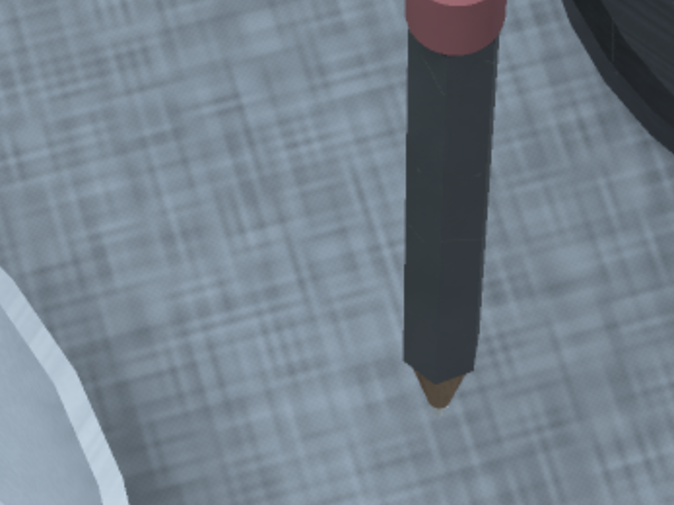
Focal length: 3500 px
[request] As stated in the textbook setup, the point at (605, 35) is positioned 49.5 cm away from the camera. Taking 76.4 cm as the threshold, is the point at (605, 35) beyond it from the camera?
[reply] No.
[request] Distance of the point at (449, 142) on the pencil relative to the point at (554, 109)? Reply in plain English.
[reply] 14.5 cm
